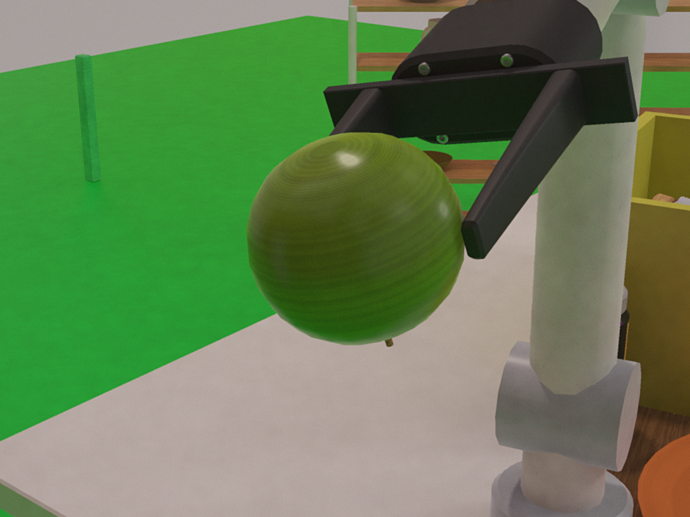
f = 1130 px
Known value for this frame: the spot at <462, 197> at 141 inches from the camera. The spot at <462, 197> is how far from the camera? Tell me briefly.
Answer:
141 inches.
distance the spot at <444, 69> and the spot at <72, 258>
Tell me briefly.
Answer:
108 inches
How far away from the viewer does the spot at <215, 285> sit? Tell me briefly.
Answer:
That's 114 inches.
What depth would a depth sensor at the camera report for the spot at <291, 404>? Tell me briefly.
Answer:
The depth is 36 inches.
